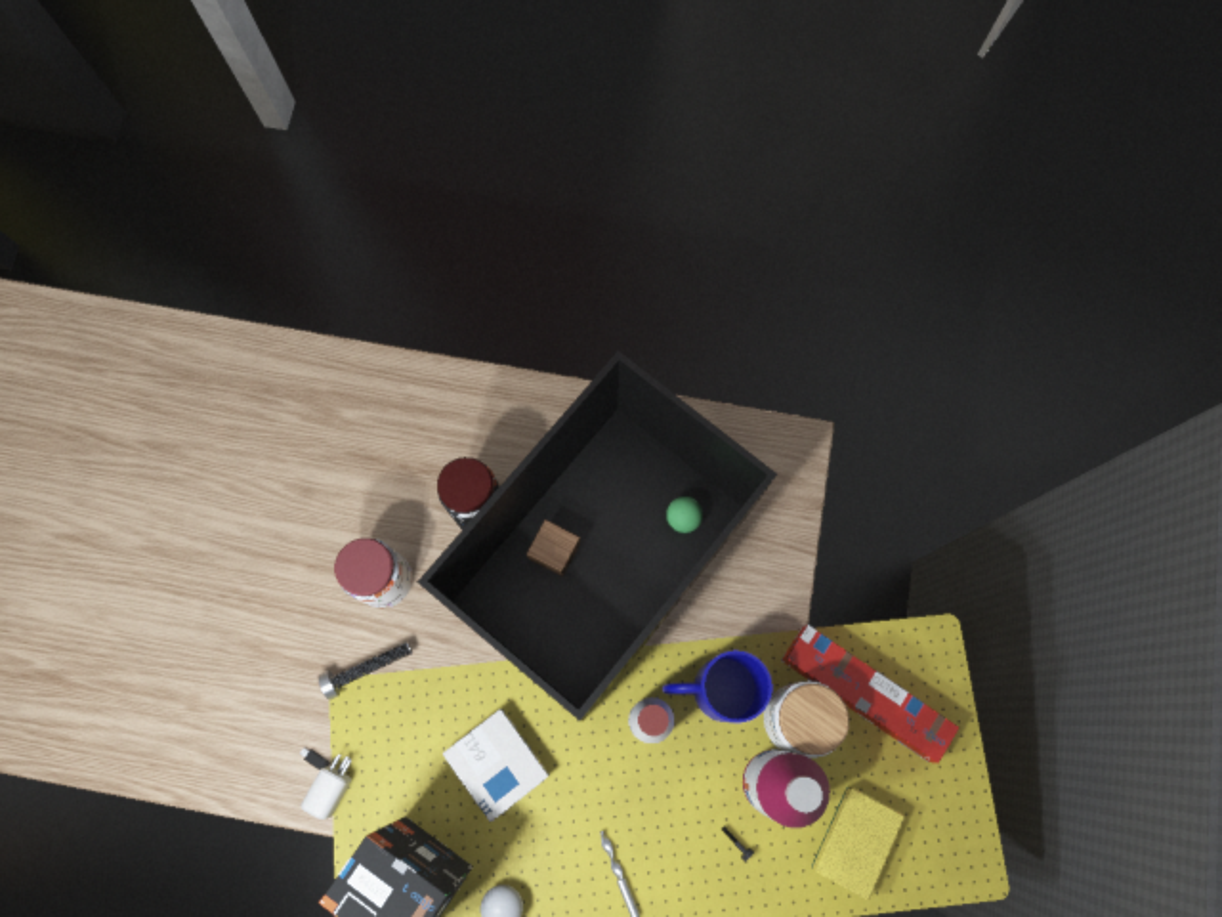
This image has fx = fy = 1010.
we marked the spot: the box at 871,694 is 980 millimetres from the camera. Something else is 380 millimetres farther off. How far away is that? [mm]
1360
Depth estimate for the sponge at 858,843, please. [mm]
954
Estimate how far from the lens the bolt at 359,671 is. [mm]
997
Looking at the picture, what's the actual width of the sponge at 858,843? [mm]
60
